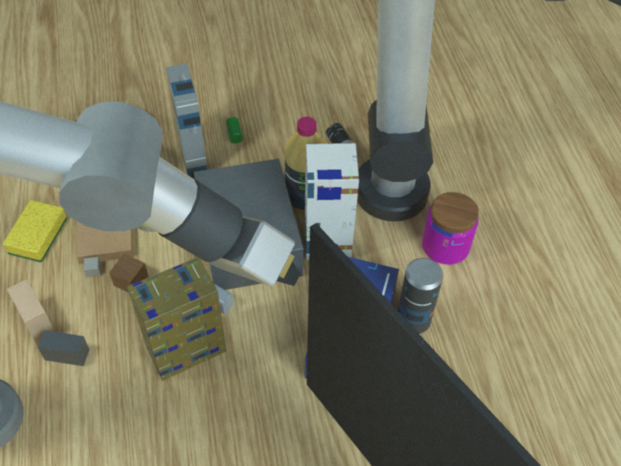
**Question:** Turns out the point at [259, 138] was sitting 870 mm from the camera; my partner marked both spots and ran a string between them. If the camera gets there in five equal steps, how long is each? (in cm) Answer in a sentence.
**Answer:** That would be 17.4 centimeters.

